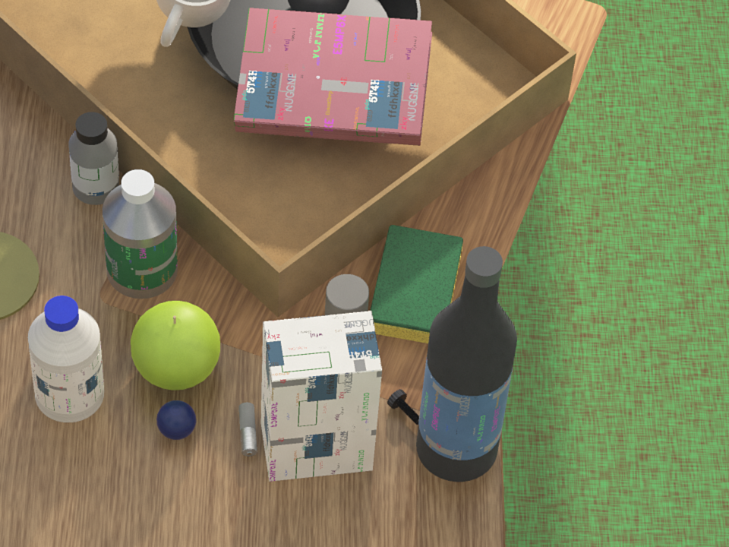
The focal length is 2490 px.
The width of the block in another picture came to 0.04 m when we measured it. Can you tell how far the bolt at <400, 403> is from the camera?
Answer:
2.32 m
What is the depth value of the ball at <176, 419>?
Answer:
2.27 m
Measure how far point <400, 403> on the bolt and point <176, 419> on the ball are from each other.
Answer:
0.21 m
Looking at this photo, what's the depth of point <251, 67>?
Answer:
2.45 m
